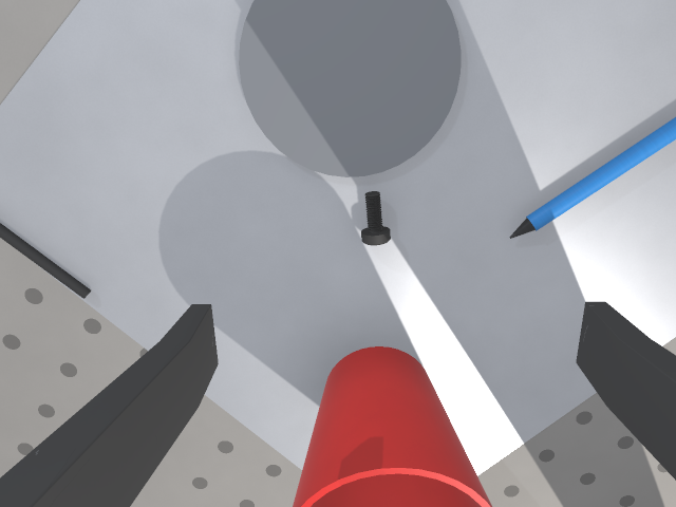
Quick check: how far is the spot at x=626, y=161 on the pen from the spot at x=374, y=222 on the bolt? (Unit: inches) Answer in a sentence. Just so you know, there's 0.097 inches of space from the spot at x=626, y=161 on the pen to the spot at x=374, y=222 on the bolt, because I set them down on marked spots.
0.097 inches can't be right. It looks like about 5 inches.
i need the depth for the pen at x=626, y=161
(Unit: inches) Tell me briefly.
Looks like 10 inches.
